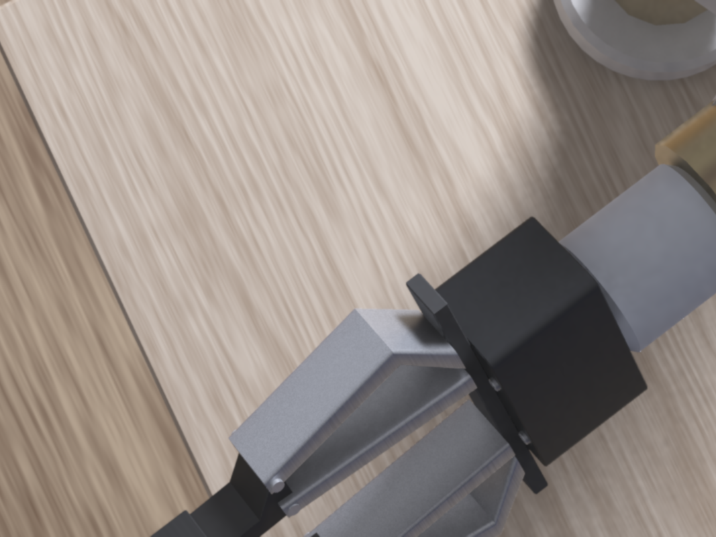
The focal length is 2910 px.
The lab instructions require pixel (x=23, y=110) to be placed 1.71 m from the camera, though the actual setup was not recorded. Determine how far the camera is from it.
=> 2.3 m.
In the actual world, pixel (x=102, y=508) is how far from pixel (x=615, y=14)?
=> 1.06 m.
